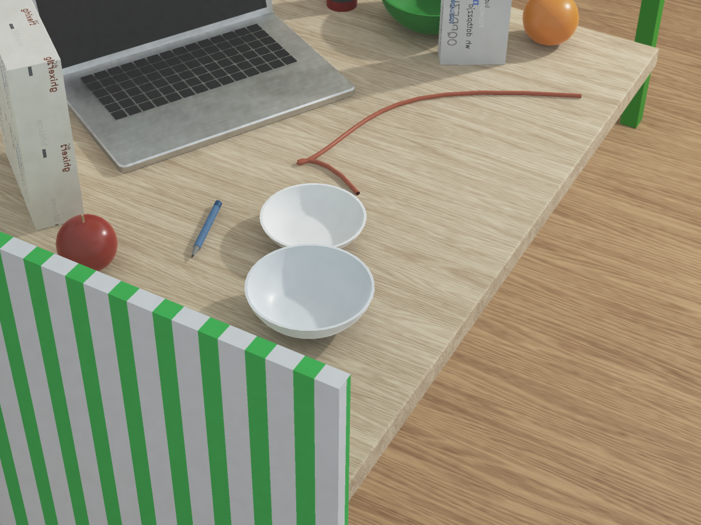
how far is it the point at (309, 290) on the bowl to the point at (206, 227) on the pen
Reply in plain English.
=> They're about 0.16 m apart.
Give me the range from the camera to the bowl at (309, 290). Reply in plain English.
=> 1.45 m.
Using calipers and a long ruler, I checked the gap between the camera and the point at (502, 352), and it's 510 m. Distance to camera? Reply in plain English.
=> Roughly 2.55 m. The 510 m figure must have the wrong number or unit.
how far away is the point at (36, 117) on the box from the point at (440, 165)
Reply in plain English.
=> Close to 0.49 m.
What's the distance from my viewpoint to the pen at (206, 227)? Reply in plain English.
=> Its depth is about 1.52 m.
